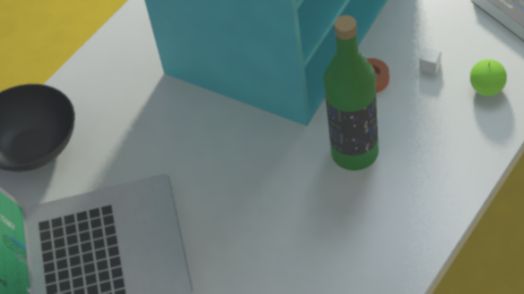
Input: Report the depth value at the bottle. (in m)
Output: 1.69 m
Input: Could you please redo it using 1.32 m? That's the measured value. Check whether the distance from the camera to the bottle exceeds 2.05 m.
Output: No
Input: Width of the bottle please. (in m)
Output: 0.06 m
